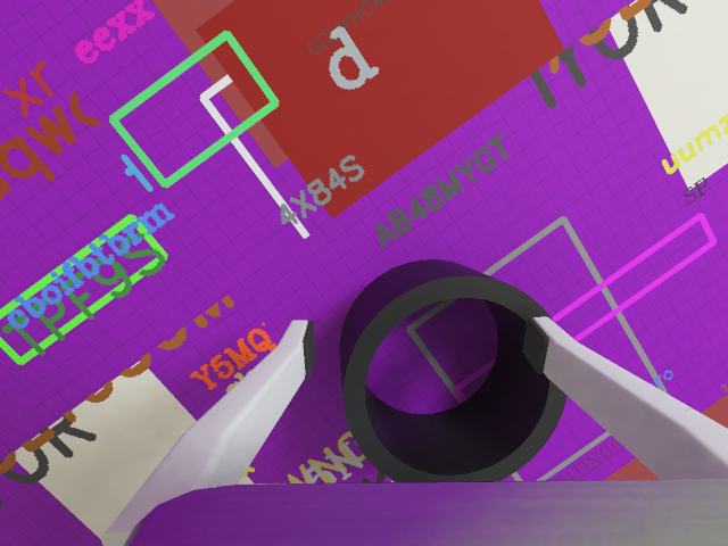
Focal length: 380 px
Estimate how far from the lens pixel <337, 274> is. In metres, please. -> around 0.188 metres
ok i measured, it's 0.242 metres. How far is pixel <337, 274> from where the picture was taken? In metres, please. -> 0.242 metres
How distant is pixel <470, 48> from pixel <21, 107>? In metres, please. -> around 0.257 metres
